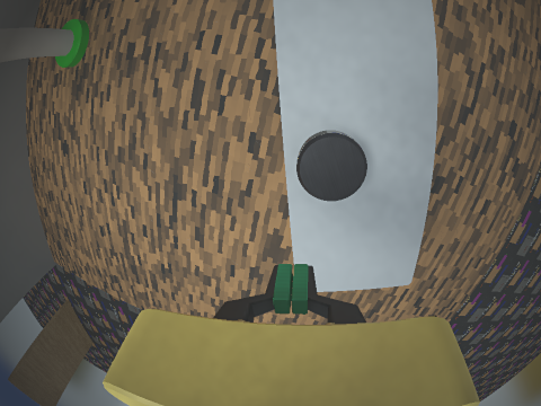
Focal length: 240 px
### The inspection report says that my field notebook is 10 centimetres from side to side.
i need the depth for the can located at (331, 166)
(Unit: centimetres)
27.3

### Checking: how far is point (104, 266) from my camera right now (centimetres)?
48.2

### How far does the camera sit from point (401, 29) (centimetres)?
21.7

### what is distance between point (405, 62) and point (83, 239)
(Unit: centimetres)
70

